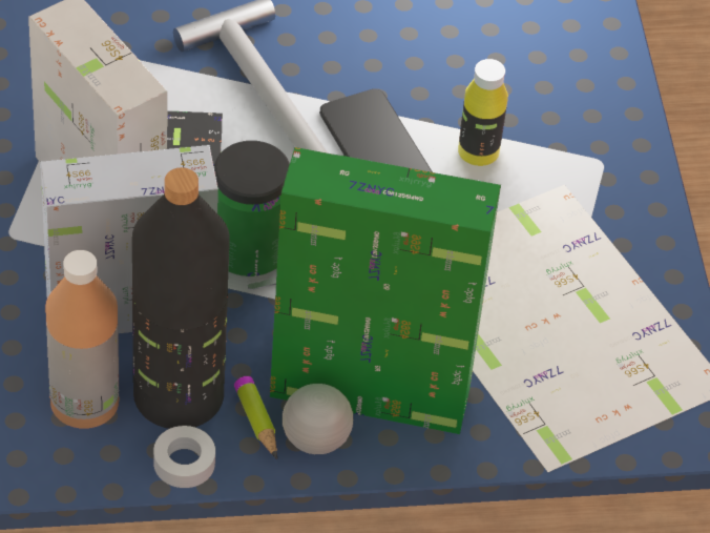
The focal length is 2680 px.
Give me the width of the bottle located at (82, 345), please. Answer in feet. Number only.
0.2
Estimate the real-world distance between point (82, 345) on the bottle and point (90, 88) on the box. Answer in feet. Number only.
0.9
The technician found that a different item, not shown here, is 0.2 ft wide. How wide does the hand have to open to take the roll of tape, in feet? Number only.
0.2
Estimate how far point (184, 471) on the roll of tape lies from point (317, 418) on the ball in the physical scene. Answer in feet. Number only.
0.4
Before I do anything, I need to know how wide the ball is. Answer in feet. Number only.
0.2
